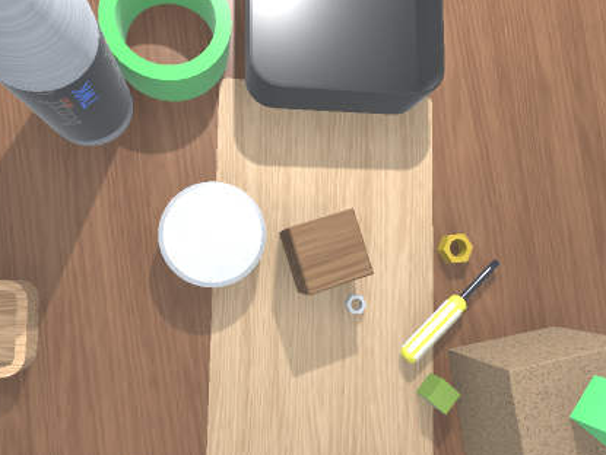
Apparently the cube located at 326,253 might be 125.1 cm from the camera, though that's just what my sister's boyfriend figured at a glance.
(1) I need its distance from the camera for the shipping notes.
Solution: 37.8 cm.
